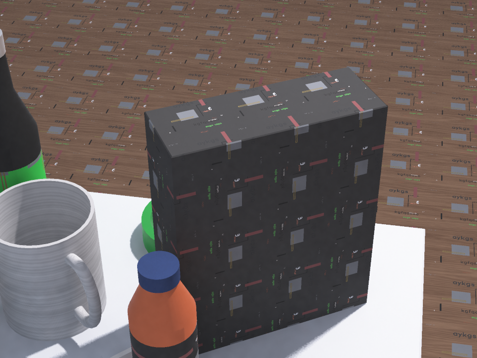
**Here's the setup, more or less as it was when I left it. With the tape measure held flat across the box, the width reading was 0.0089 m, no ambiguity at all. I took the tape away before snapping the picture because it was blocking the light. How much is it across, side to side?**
Roughly 0.186 m. The 0.0089 m figure must have the wrong number or unit.

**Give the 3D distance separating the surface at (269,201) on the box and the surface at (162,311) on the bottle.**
0.119 m

